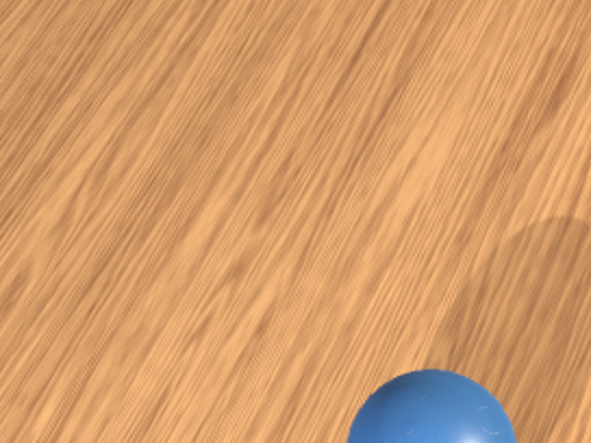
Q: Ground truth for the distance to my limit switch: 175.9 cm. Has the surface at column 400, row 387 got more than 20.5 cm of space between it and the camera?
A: Yes.
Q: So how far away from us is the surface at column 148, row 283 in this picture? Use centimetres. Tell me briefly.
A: About 40.7 cm.
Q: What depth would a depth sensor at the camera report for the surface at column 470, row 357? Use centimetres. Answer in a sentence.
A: That's 34.2 cm.
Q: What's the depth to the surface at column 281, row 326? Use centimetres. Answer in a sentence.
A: The camera is 37.6 cm from the surface at column 281, row 326.
